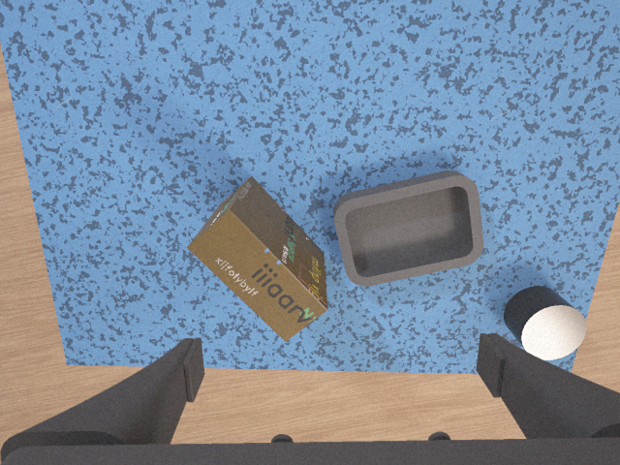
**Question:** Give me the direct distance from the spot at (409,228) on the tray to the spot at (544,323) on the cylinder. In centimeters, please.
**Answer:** 12.7 cm

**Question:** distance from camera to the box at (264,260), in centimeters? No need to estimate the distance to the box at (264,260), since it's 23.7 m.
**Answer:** That 23.7 m doesn't fit this picture. I'd estimate 23.7 cm.

